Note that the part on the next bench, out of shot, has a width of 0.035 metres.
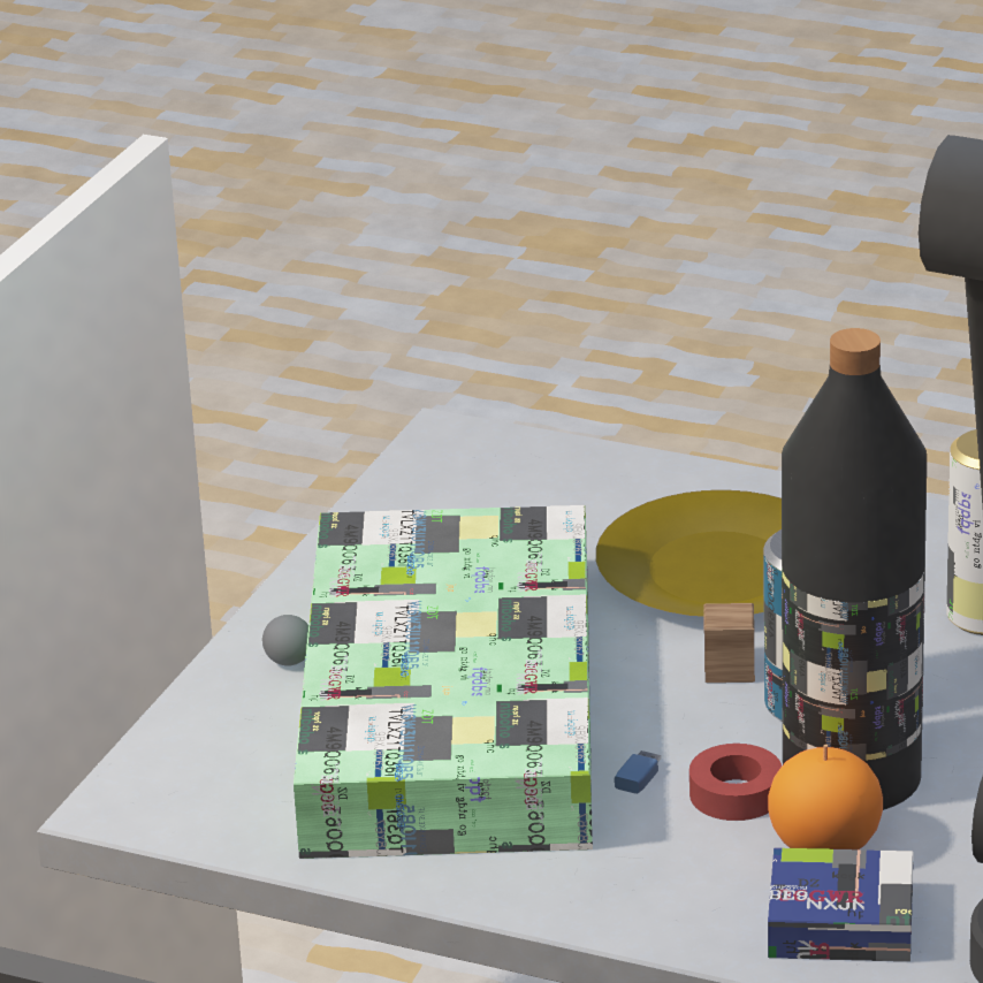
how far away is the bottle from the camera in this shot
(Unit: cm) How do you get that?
Actual size ~ 8.7 cm
Endpoints: (782, 569), (924, 569)
Size in pixels = 924 - 782 = 142 px
Focal length ~ 3910 px
Distance = focal length * actual size / size in pixels = 3910 * 8.7 / 142 = 239.6 cm
